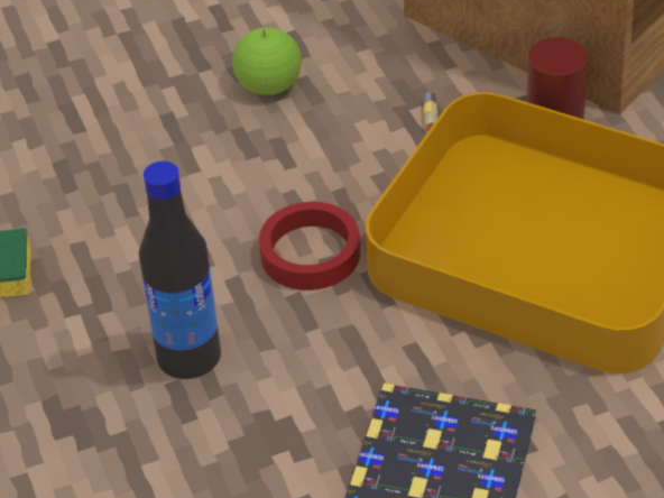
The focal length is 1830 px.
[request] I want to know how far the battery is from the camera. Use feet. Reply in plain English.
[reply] The depth of the battery is 6.3 ft.
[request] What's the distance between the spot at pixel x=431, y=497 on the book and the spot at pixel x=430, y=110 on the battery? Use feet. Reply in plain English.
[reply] A string stretched from the spot at pixel x=431, y=497 on the book to the spot at pixel x=430, y=110 on the battery would measure 1.6 ft.
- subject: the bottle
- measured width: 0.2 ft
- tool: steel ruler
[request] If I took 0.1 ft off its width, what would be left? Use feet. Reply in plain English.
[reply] That would be 0.1 ft.
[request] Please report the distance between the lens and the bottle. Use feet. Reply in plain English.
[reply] The bottle is at a depth of 5.5 ft.
